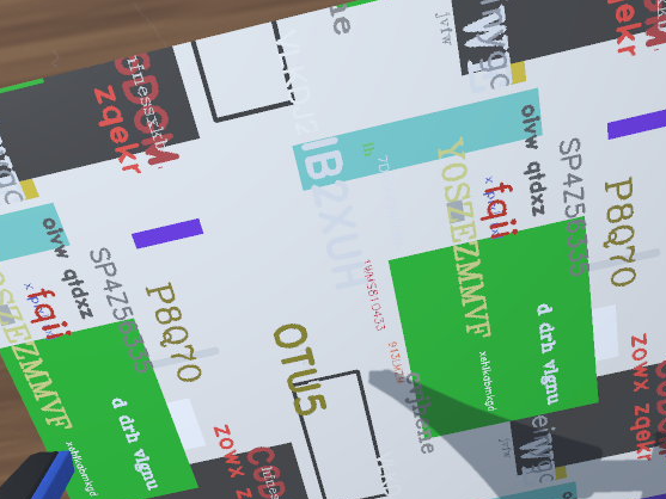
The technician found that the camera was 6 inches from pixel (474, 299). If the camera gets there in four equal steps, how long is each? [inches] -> 1.5 inches
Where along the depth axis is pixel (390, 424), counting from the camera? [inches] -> about 6.5 inches
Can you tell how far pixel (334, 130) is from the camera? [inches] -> about 5.3 inches
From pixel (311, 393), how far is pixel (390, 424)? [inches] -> about 1 inch
